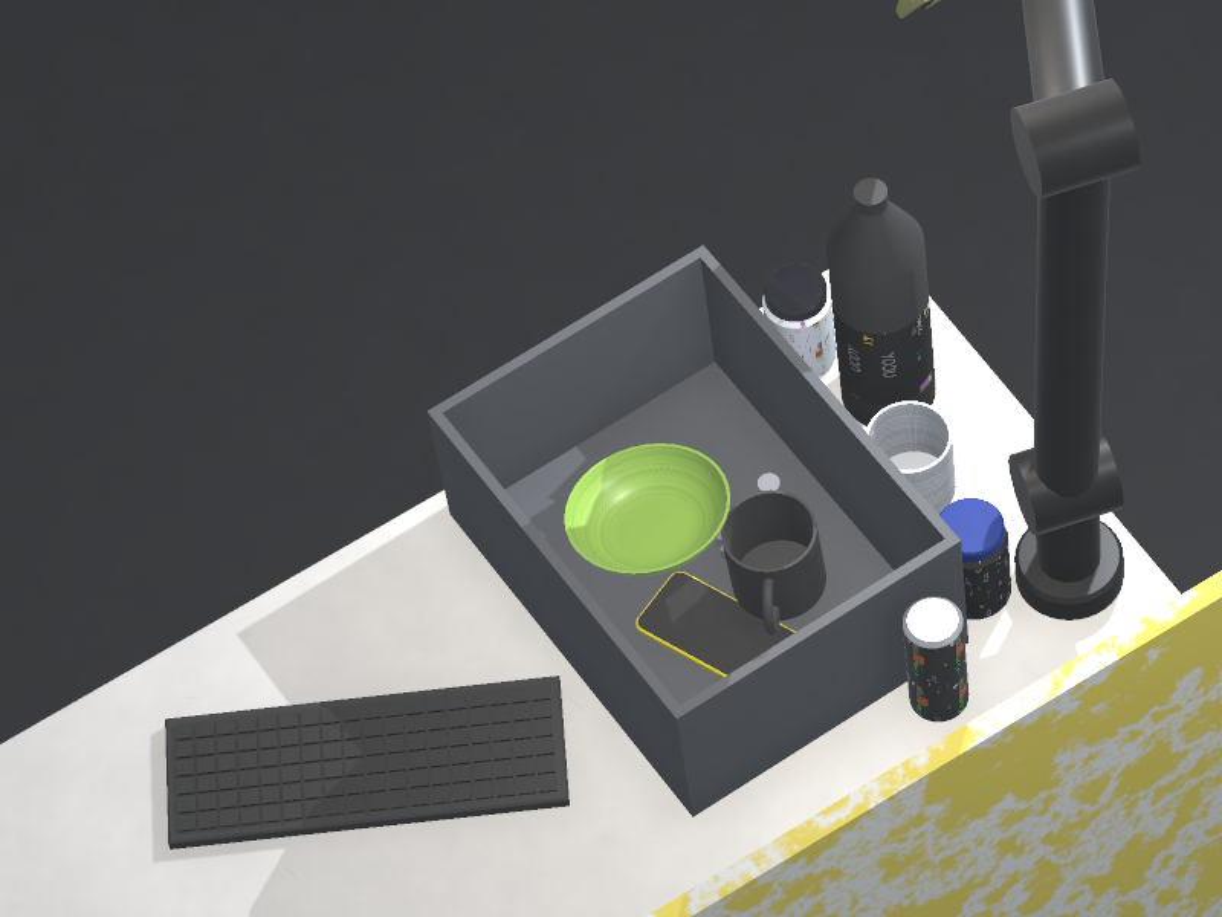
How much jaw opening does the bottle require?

0.08 metres

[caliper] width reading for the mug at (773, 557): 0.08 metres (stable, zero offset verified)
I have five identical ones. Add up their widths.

0.4 metres

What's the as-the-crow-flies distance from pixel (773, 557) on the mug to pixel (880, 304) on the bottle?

0.24 metres

